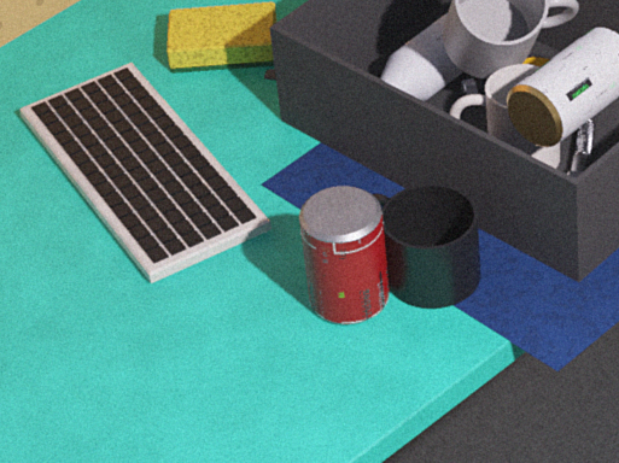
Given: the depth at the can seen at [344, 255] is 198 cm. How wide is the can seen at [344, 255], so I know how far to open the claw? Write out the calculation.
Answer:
Distance from the camera ≈ 198.0 cm (your figure)
Edges: (304, 260), (384, 250)
Size in the image = √((384 - 304)² + (260 - 250)²) = 81 px
Focal length ≈ 2340 px
Real size = distance from the camera × size in the image / focal length = 198.0 × 81 / 2340 = 6.9 cm
